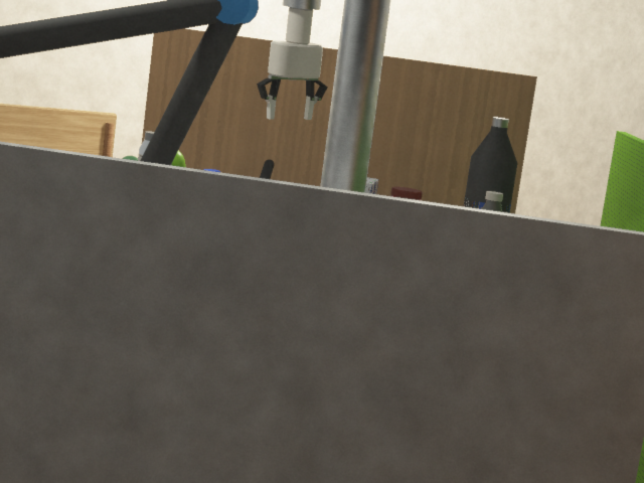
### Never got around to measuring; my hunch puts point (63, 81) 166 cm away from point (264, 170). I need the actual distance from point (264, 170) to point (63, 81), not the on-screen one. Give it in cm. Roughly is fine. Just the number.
225

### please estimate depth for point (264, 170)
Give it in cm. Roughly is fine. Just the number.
260

